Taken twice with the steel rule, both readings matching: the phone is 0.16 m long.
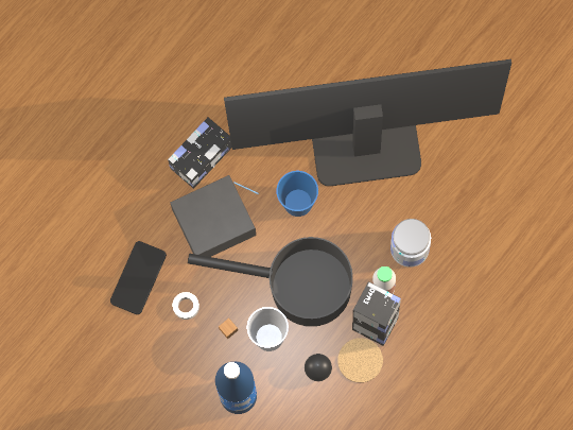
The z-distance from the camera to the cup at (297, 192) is 5.32 m.
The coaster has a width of 0.1 m.
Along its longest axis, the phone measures 0.16 m.
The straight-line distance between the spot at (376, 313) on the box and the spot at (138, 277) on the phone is 0.61 m.
